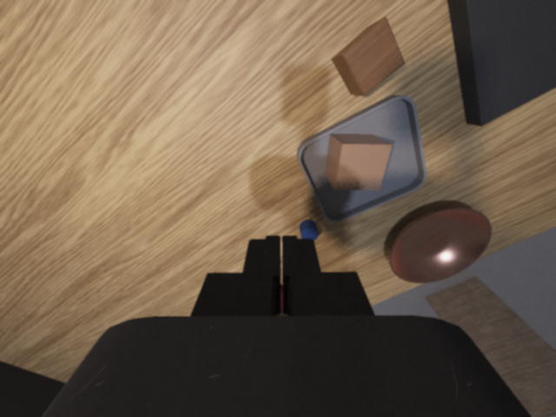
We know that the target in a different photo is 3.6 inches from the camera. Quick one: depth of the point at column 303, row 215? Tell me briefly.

Approximately 12 inches.

